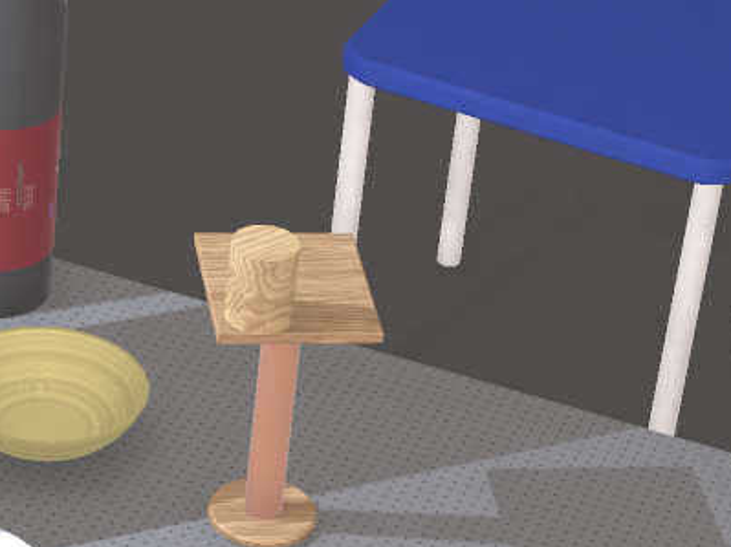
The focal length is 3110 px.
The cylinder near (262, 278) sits 1.87 meters from the camera.
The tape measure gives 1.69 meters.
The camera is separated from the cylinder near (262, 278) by 1.69 meters.
